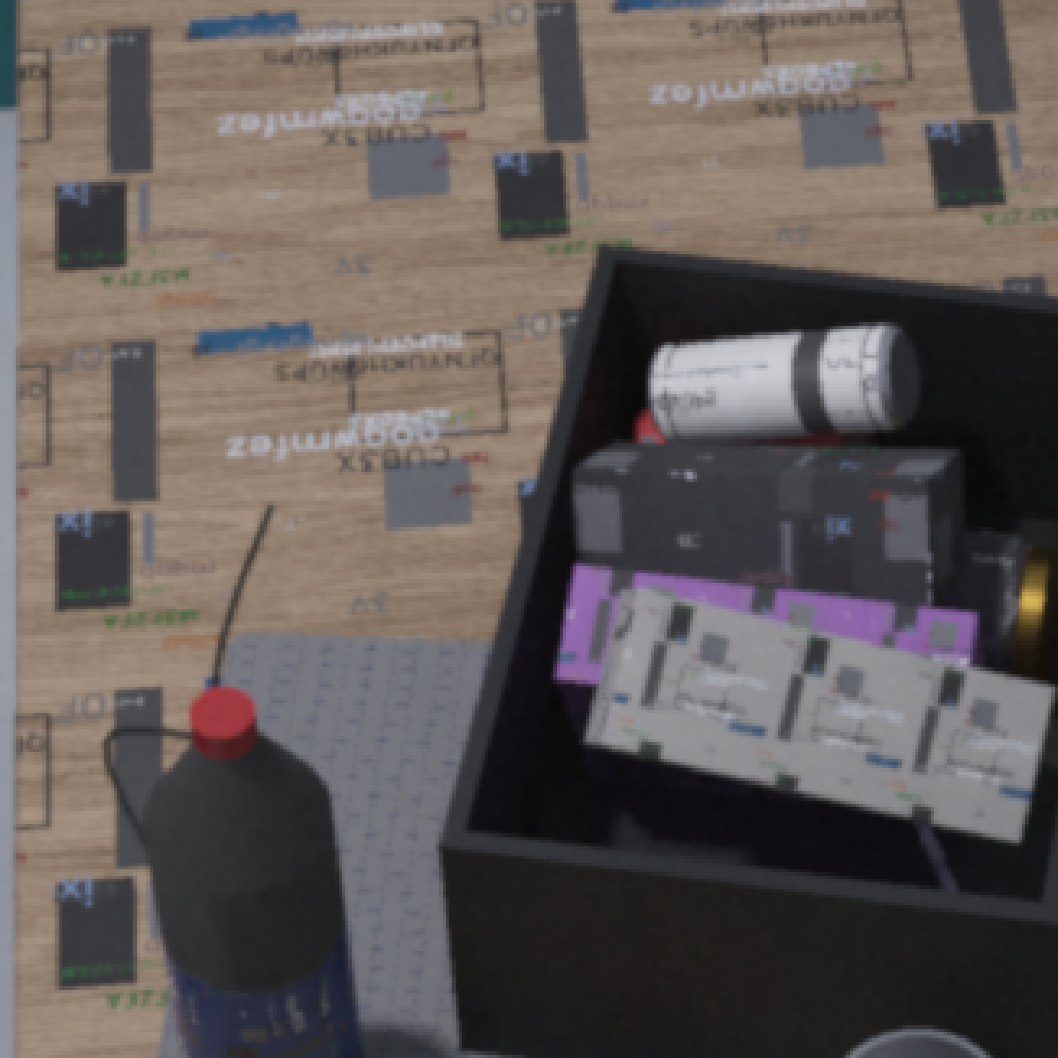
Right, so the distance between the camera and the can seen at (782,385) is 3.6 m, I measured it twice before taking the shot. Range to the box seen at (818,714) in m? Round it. 3.3 m from the camera.
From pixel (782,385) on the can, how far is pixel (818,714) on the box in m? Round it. It comes to 0.3 m.
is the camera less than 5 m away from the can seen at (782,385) Yep.
